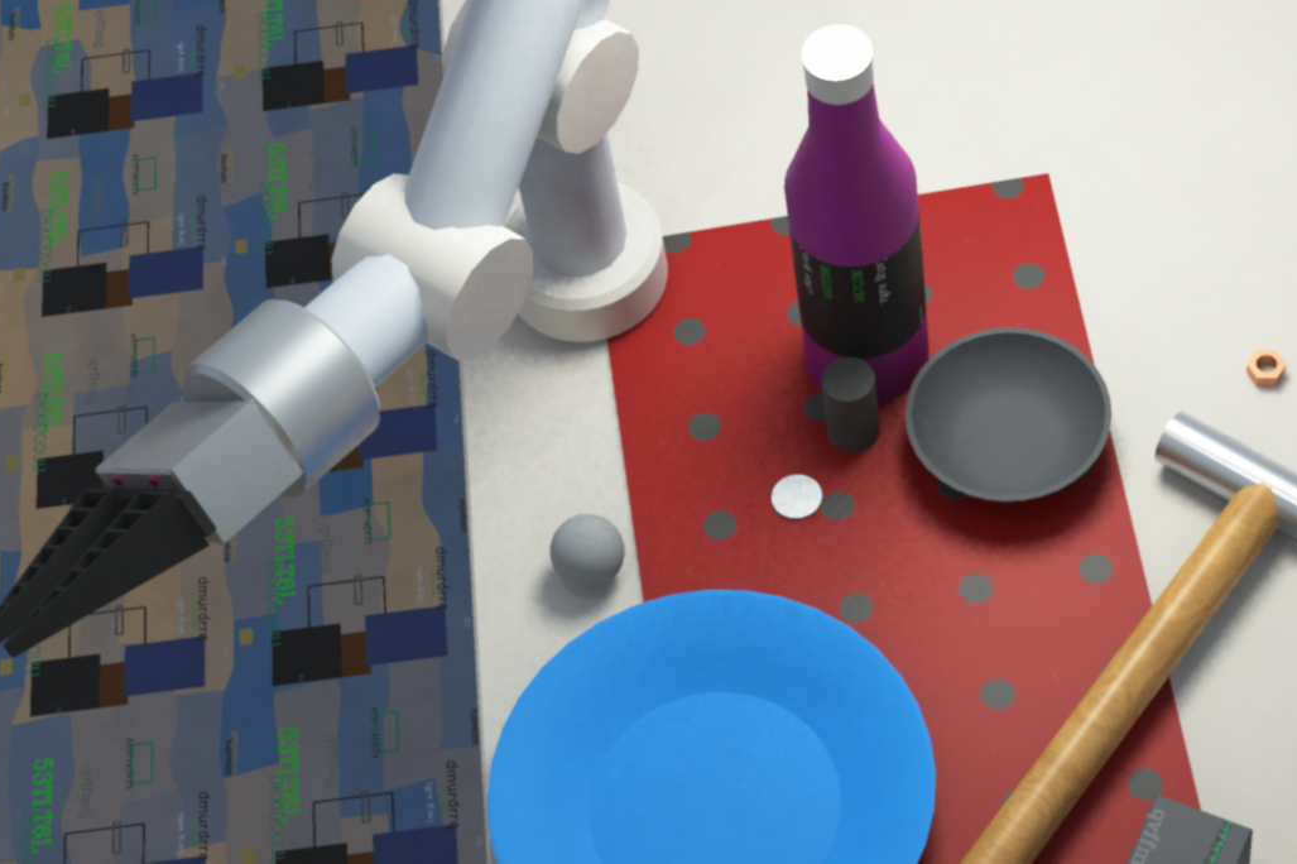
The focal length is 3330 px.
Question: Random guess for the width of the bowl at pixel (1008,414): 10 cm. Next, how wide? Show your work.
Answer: Depth ≈ 156.3 cm
Opposite edges: (906, 414), (1110, 414)
Size in the image = 1110 - 906 = 204 px
Real size = depth * size in the image / focal length = 156.3 * 204 / 3330 = 9.6 cm
